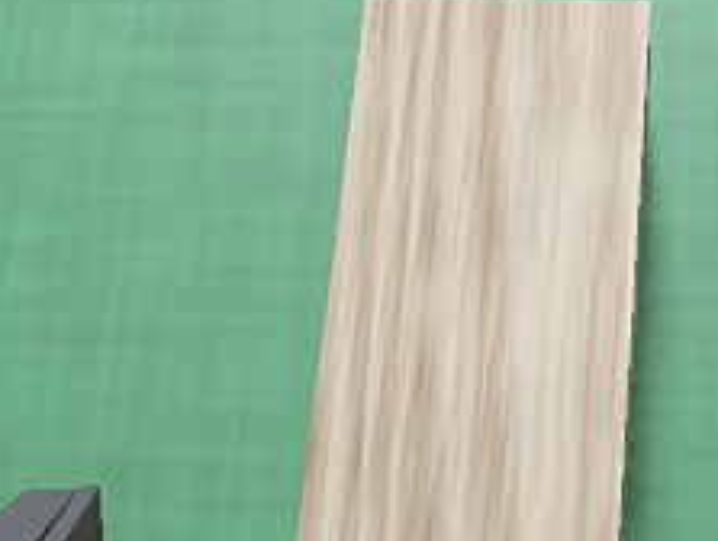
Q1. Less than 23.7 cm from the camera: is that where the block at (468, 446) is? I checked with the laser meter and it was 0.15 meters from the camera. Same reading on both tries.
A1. yep

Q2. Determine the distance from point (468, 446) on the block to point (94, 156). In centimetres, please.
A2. 7.7 cm

